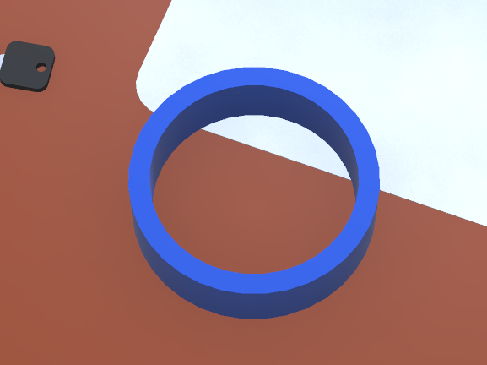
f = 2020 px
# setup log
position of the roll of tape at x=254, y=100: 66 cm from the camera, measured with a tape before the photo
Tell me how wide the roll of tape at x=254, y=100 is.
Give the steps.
Distance from the camera = 66.0 cm, as given
Edge pixels: (129, 193), (378, 193)
Apparent span = 378 - 129 = 249 px
Physical span = distance from the camera * apparent span / focal length = 66.0 * 249 / 2020 = 8.1 cm
